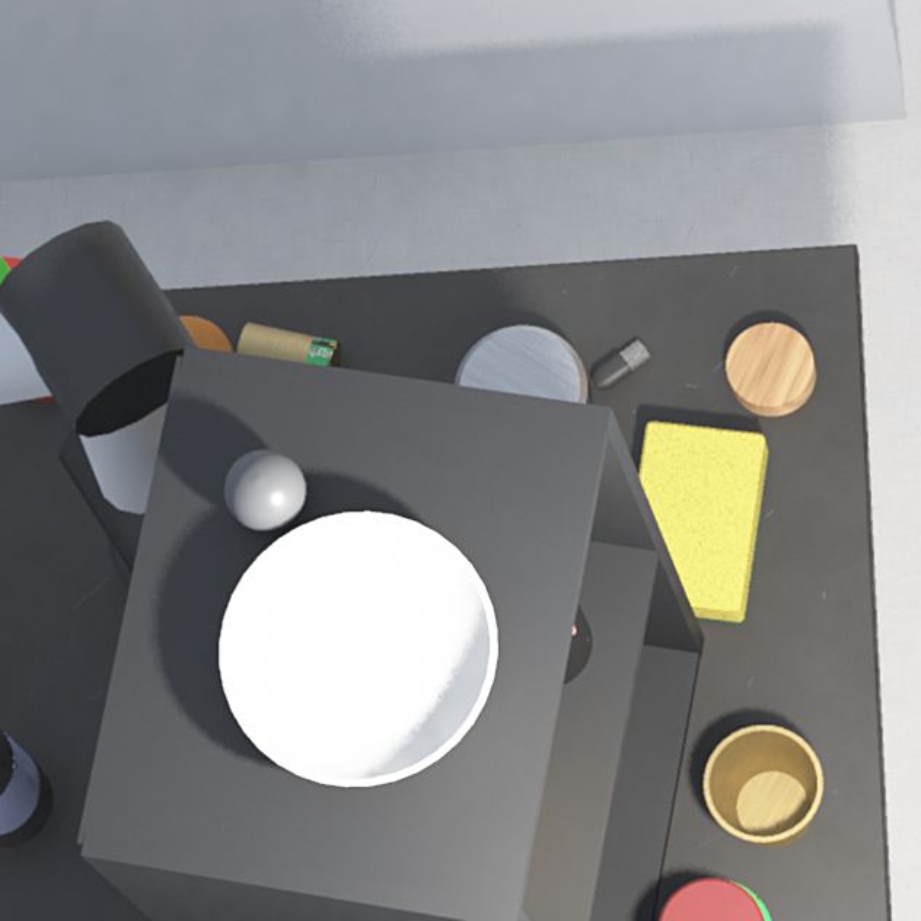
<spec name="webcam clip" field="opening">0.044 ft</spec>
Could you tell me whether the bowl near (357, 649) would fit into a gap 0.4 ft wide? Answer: no
